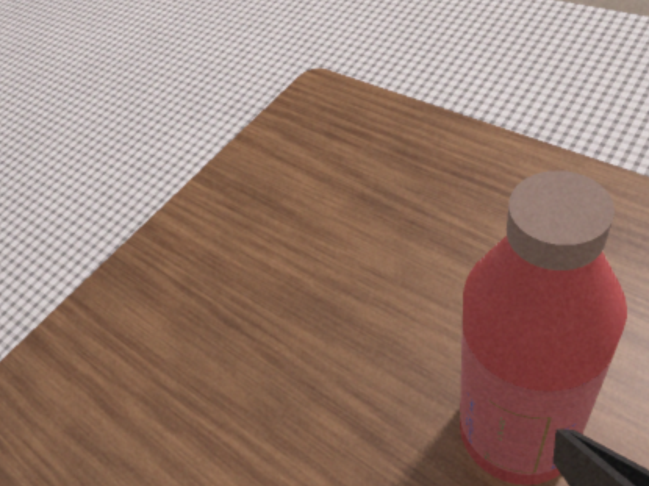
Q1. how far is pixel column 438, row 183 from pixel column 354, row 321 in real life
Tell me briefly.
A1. 120 millimetres or so.

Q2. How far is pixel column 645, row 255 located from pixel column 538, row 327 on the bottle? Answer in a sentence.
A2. I get 206 millimetres.

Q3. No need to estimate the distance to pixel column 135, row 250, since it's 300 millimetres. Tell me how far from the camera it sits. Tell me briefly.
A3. Using the given value, 300 millimetres.

